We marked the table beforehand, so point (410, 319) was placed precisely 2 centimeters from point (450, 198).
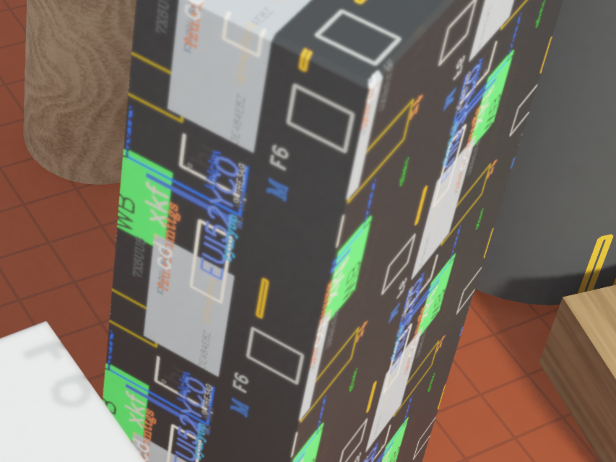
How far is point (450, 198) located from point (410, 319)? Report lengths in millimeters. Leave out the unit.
20
